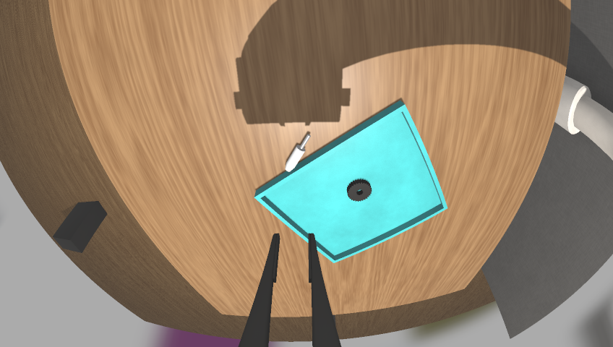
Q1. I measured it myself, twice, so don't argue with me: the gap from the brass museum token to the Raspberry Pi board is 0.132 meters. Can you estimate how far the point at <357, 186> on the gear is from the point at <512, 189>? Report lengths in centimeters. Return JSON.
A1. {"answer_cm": 29.8}

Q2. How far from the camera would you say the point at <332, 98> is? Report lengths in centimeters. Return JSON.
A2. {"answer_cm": 22}

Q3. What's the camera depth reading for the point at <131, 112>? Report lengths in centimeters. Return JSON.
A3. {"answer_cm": 21.9}

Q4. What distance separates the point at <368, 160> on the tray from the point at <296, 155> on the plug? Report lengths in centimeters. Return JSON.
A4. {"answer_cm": 8.2}

